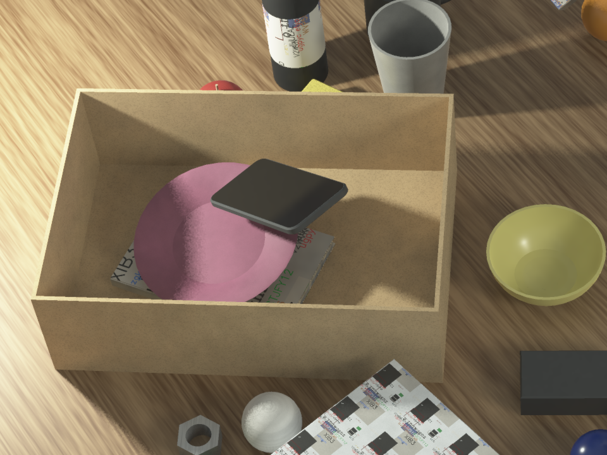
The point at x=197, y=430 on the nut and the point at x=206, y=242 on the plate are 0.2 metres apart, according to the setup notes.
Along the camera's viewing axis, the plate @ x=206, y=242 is 1.9 metres out.
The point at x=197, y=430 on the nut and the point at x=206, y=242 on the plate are 0.2 metres apart.
